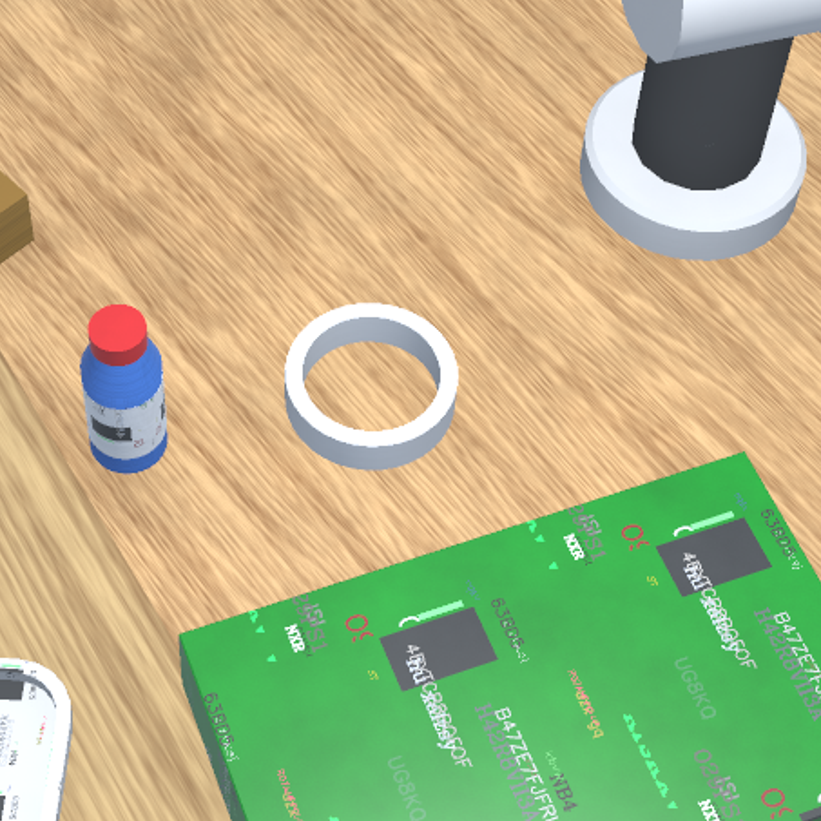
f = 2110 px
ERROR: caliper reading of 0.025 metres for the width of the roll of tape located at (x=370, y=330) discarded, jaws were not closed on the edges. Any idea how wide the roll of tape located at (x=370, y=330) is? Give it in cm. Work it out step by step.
Depth ≈ 114.9 cm
Endpoints: (285, 386), (455, 386)
Span in the image = 455 − 285 = 170 px
Real span = depth × span in the image / focal length = 114.9 × 170 / 2110 = 9.3 cm
